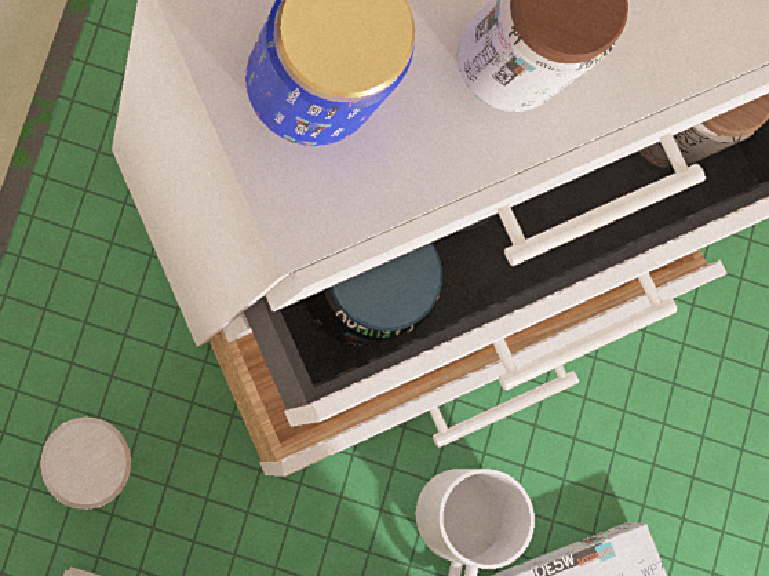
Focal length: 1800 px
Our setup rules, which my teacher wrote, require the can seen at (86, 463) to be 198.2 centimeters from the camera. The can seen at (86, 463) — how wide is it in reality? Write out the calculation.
Depth ≈ 147.6 cm
Edges: (42, 463), (130, 463)
Size in pixels = 130 - 42 = 88 px
Real size = depth · size in pixels / focal length = 147.6 · 88 / 1800 = 7.2 cm
